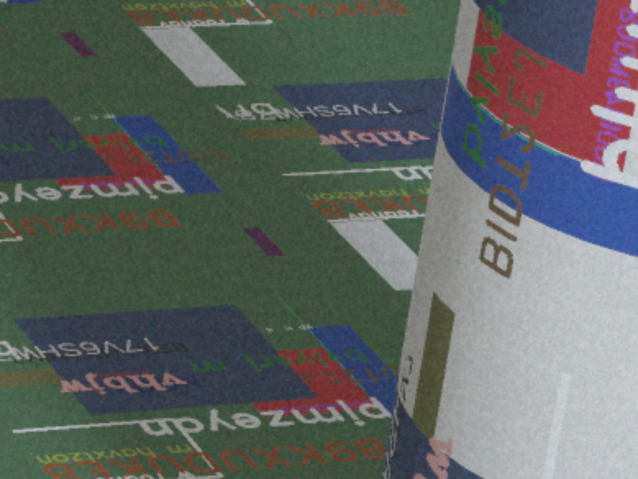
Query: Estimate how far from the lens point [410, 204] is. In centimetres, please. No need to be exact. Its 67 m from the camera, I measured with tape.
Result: That 67 m doesn't fit this picture. I'd estimate 67 cm.
